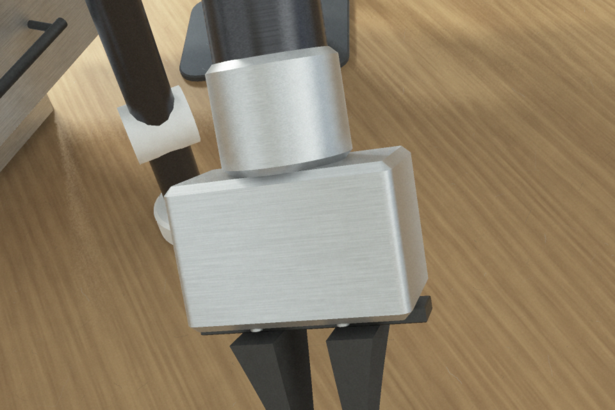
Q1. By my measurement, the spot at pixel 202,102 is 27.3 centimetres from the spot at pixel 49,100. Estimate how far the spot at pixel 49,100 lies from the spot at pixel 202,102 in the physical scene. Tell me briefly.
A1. Straight line: 27.3 centimetres.

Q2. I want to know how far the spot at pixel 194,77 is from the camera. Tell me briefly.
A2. 139.8 centimetres from the camera.

